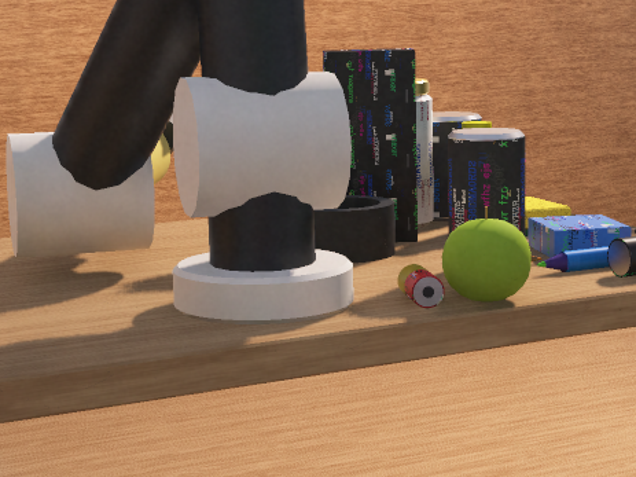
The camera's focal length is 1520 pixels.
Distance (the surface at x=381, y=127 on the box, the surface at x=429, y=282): 12.5 inches.
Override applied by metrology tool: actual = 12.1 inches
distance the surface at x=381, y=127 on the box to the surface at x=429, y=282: 12.1 inches.
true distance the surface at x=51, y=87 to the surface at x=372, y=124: 104.2 inches.
